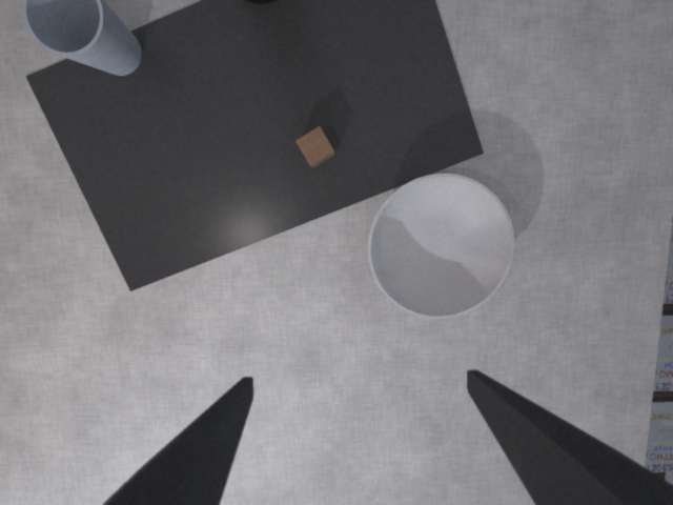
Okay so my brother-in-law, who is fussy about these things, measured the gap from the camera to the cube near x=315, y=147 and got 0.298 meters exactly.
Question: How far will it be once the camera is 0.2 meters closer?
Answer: That comes to 0.098 meters.

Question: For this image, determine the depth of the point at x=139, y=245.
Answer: That's 0.334 meters.

